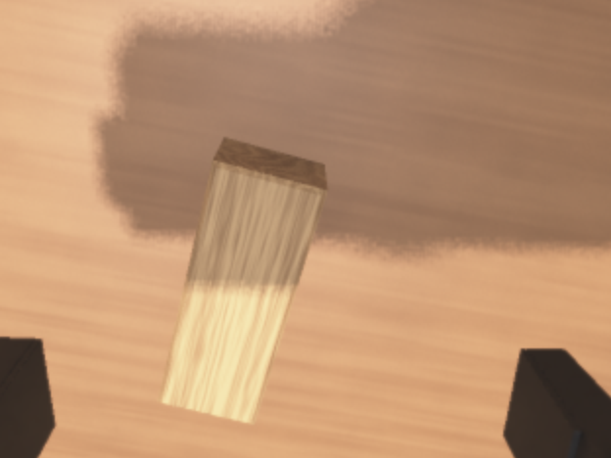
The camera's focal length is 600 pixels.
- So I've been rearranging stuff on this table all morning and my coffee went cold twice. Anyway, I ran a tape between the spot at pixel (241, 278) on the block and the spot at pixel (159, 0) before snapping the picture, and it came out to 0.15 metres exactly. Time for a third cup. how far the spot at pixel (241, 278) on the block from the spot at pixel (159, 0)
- 0.15 metres
